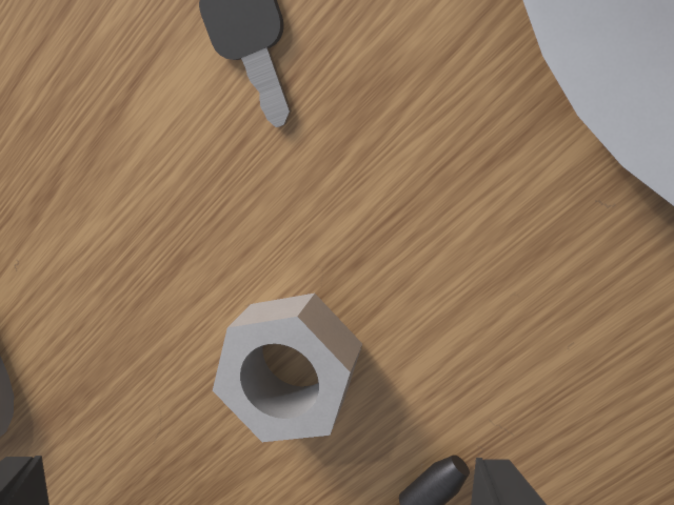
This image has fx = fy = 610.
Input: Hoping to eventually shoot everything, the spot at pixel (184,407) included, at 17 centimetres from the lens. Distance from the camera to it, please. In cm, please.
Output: 21.5
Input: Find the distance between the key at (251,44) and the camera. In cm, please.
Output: 17.2
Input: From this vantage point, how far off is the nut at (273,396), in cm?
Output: 19.3
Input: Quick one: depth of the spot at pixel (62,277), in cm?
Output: 21.1
